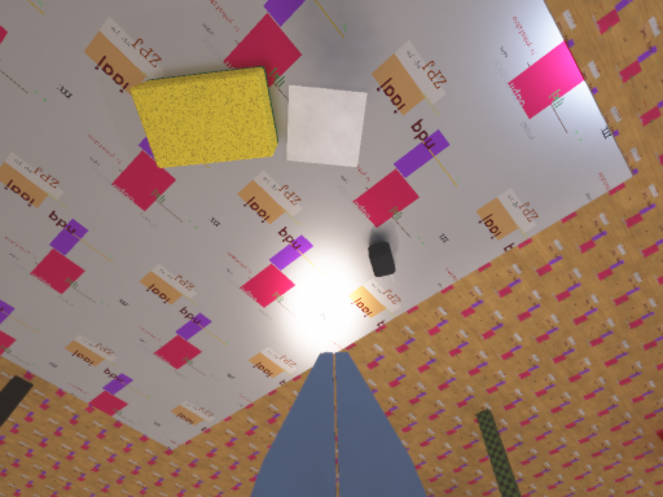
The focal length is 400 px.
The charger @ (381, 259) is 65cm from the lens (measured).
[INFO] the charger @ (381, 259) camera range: 65cm.
